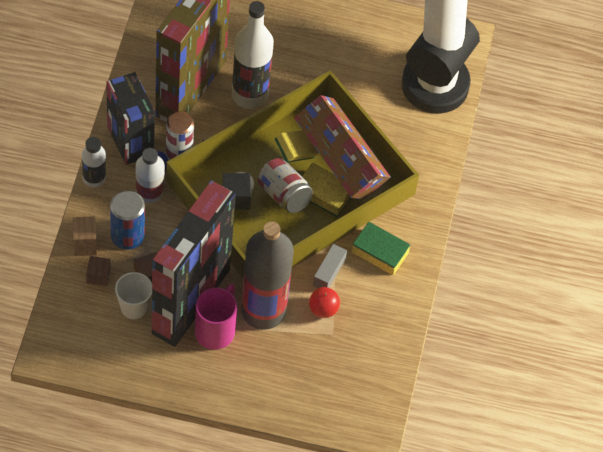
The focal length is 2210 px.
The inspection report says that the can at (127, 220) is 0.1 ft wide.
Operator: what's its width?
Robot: 0.1 ft
